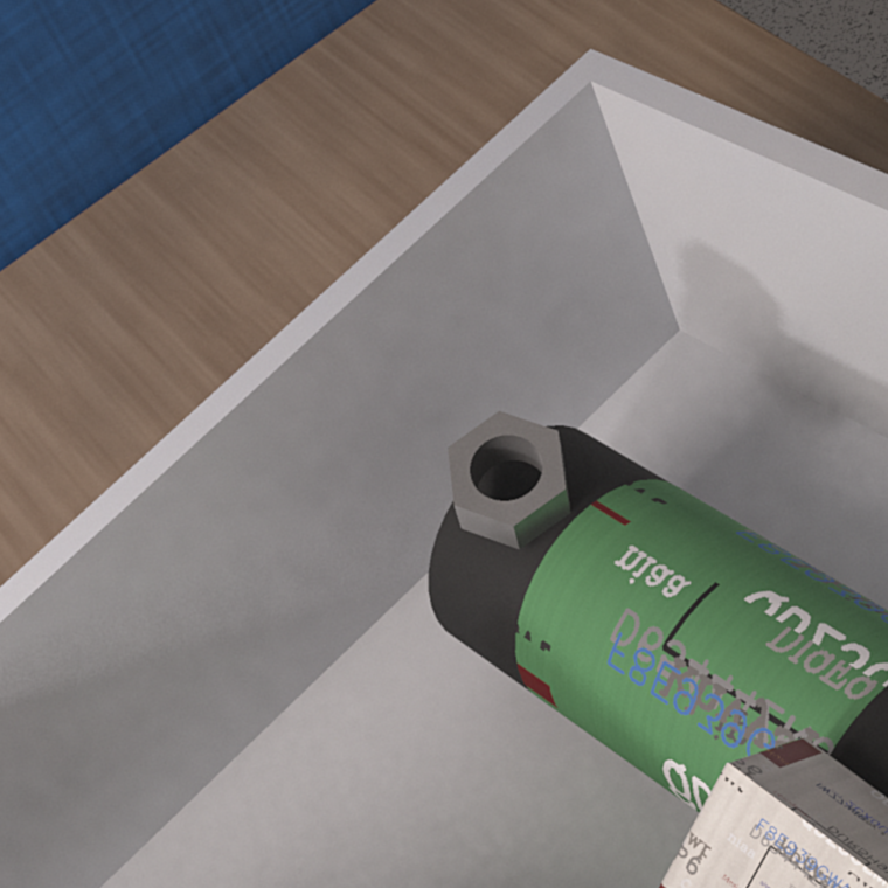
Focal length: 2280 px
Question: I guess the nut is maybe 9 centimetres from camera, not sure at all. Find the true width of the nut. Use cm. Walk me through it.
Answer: Distance from the camera ≈ 65.1 cm
Edge pixels: (452, 487), (565, 472)
Span in pixels = √((565 - 452)² + (487 - 472)²) = 114 px
Real span = distance from the camera × span in pixels / focal length = 65.1 × 114 / 2280 = 3.3 cm
